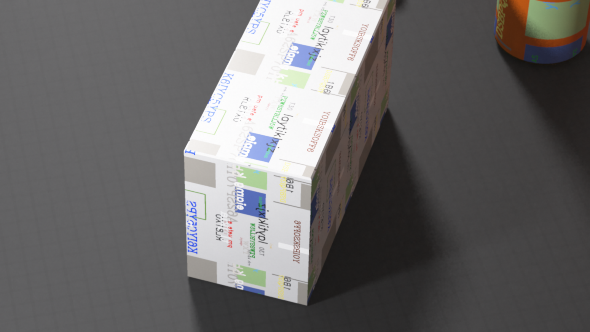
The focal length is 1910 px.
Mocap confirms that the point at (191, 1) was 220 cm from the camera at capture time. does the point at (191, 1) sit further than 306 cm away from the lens No
